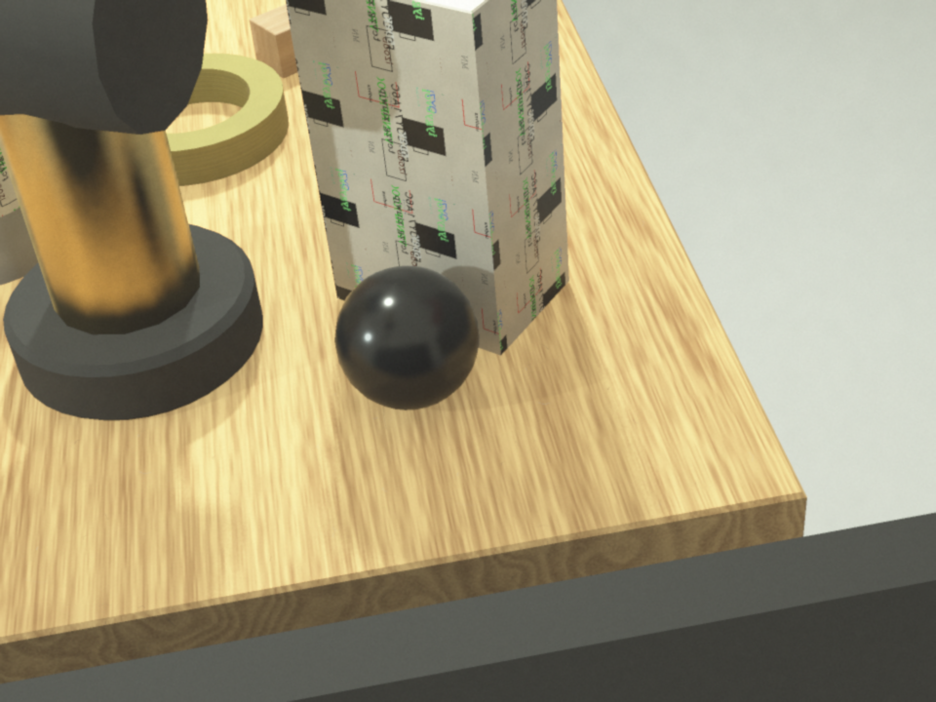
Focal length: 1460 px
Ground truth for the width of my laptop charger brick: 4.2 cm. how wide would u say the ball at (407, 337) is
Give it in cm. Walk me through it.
Distance from the camera ≈ 66.0 cm
Endpoints: (356, 287), (457, 388)
Apparent span = √((457 - 356)² + (388 - 287)²) = 143 px
True span = distance from the camera × apparent span / focal length = 66.0 × 143 / 1460 = 6.5 cm
